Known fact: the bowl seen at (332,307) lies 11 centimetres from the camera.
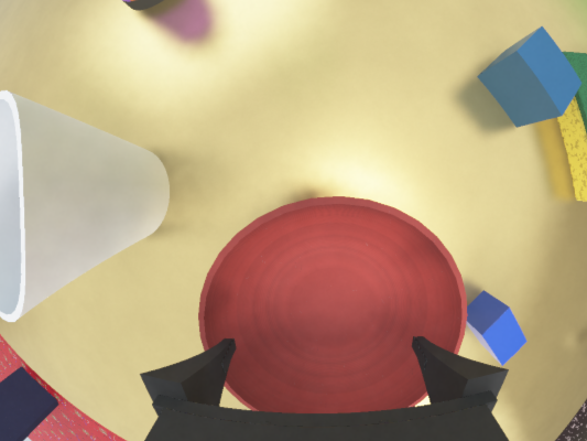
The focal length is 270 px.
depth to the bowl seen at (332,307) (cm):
11
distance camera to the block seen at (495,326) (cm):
8.3
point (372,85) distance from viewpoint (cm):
10.1
